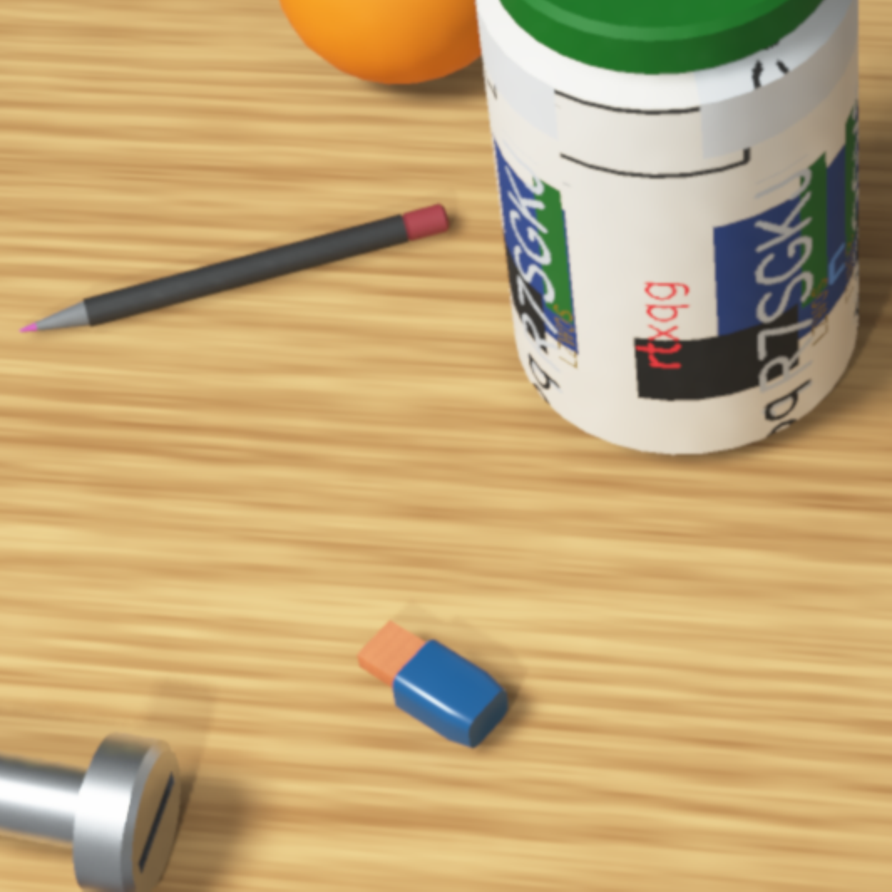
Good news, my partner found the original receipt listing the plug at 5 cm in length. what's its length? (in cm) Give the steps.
Actual size ≈ 5.0 cm (your figure)
There's nothing to calculate: the length is 5.0 cm.
